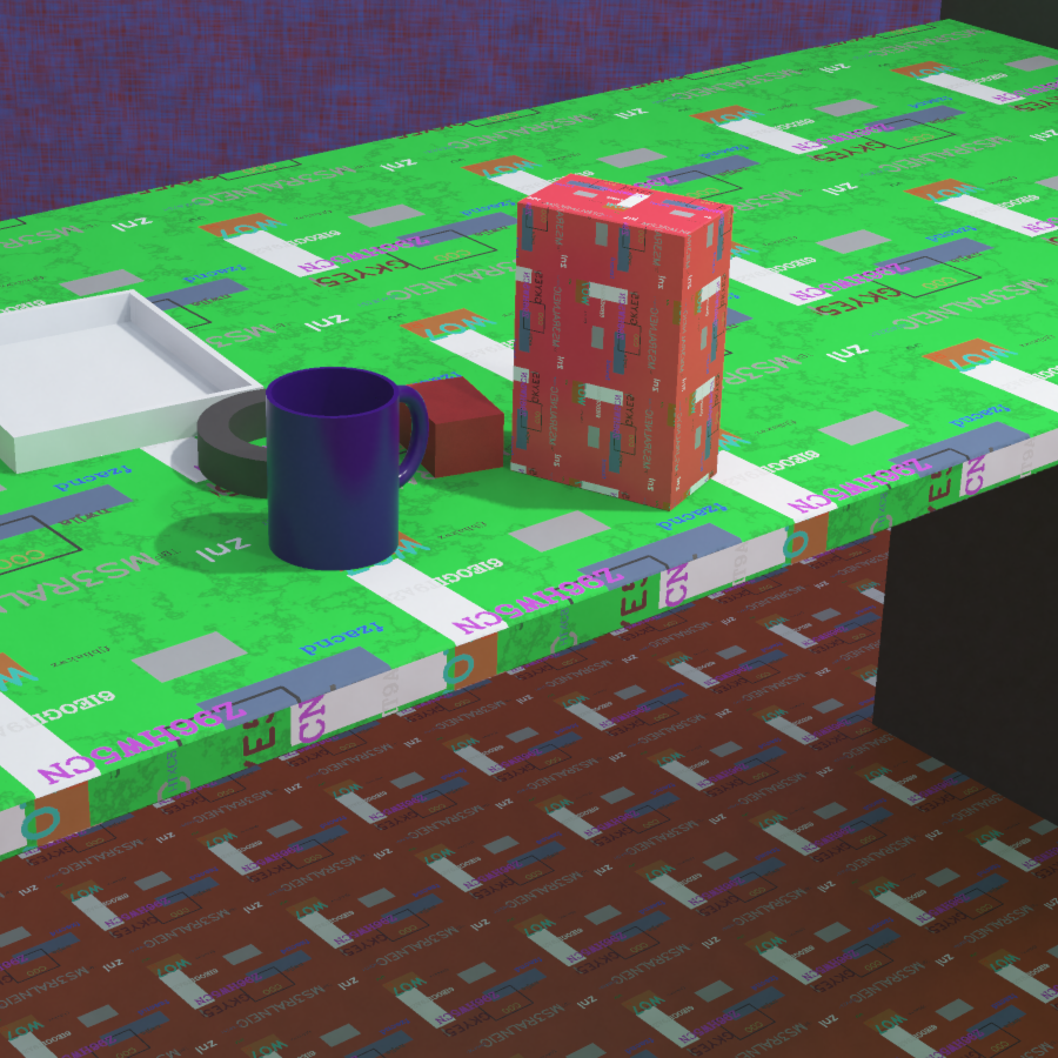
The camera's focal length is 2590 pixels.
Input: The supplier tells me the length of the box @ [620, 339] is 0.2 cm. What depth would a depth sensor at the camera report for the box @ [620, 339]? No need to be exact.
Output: around 1.5 m
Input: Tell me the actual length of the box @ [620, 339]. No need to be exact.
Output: 0.2 cm can't be right. It looks like about 0.2 m.
